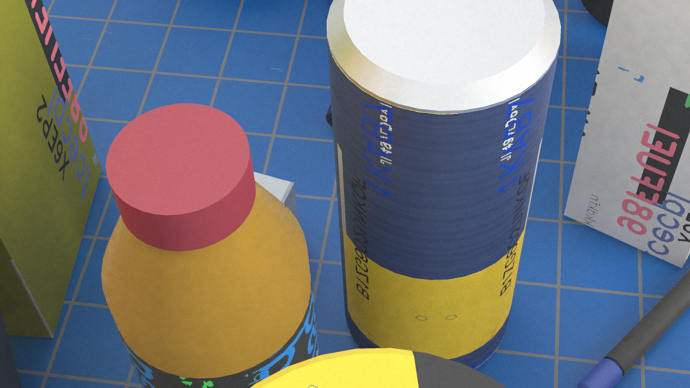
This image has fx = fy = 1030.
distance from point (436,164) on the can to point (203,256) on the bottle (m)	0.056
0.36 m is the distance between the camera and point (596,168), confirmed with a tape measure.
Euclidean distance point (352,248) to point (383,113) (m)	0.072
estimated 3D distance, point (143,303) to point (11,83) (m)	0.107
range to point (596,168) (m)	0.36
